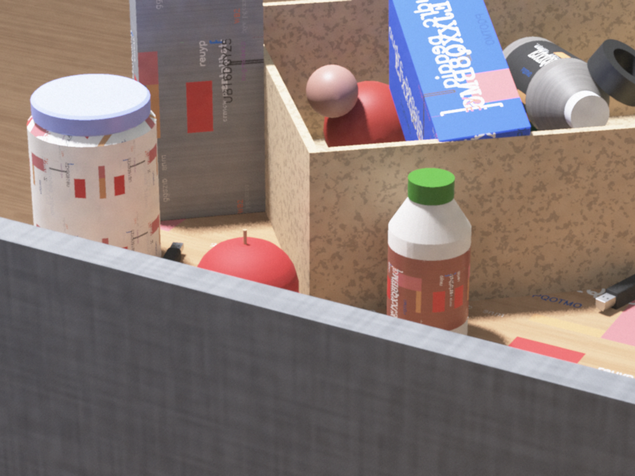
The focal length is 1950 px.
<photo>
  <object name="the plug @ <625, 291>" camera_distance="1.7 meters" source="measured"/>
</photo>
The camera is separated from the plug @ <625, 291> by 1.7 meters.
